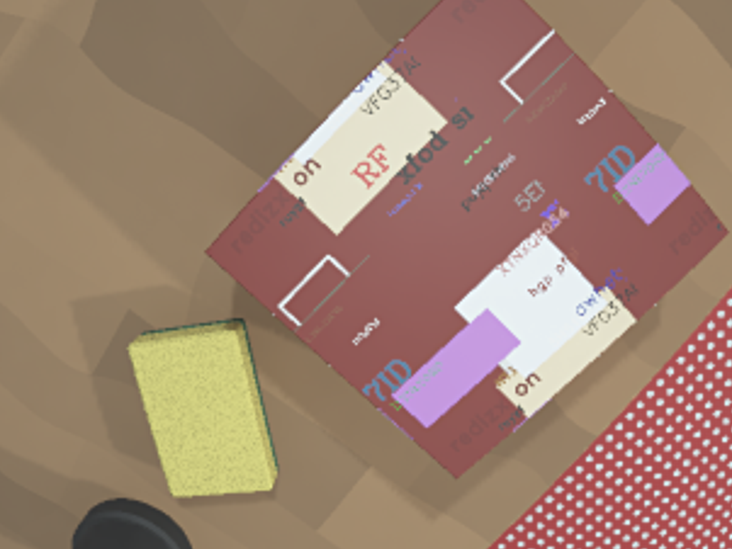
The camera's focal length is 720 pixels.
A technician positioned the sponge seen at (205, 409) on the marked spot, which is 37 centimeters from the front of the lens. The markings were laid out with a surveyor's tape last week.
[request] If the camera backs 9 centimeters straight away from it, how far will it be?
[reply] That comes to 46 centimeters.
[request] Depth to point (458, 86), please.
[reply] 27.2 centimeters from the camera.
